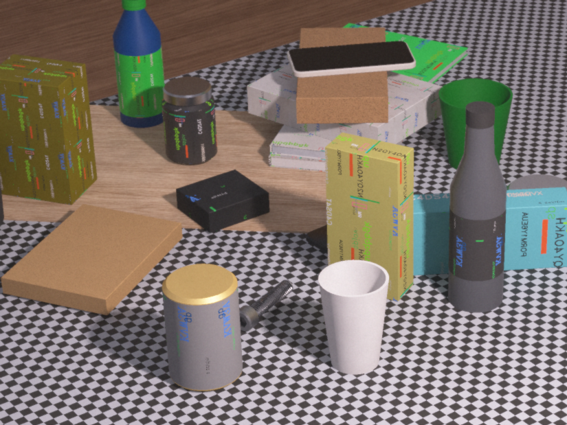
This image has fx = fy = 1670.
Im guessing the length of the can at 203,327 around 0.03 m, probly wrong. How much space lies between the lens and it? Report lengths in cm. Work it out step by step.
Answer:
Real size ~ 12.7 cm
Edge pixels: (197, 264), (208, 391)
Size in pixels = sqrt((208 - 197)**2 + (391 - 264)**2) = 127 px
Distance from the camera = focal length * real size / size in pixels = 1670 * 12.7 / 127 = 167.0 cm
